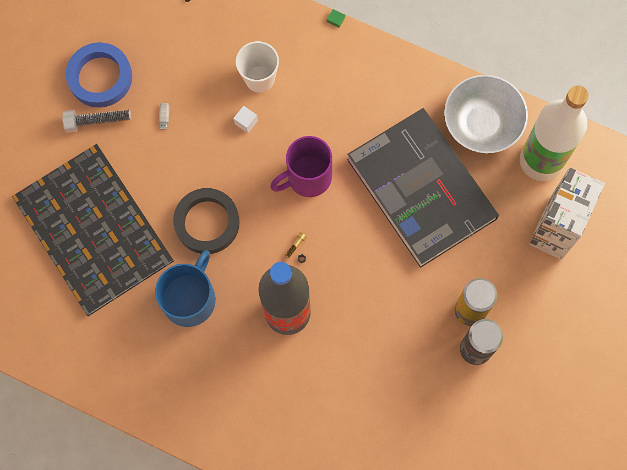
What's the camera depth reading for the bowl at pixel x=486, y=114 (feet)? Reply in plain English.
6.6 feet or so.
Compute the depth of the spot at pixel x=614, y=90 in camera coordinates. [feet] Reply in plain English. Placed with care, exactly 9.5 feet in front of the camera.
It's 9.5 feet.
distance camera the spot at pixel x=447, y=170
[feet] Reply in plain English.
It's 6.5 feet away.
